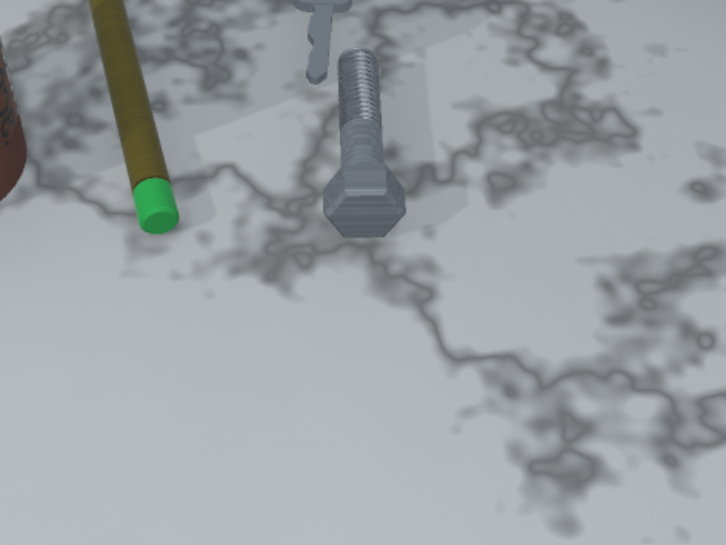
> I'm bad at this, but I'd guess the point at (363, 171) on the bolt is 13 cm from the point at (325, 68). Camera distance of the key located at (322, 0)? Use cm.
39
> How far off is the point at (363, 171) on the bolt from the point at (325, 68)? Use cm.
6
